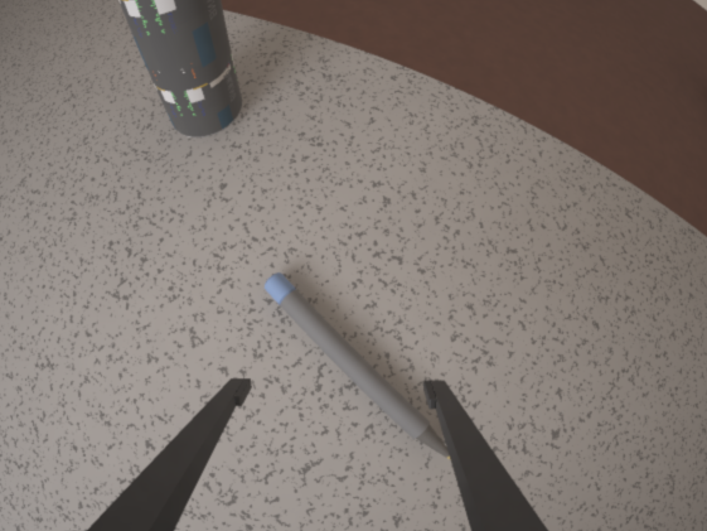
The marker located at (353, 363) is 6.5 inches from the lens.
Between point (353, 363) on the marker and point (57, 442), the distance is 6.4 inches.
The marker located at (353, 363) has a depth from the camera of 6.5 inches.
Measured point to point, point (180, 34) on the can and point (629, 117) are 65.7 inches apart.
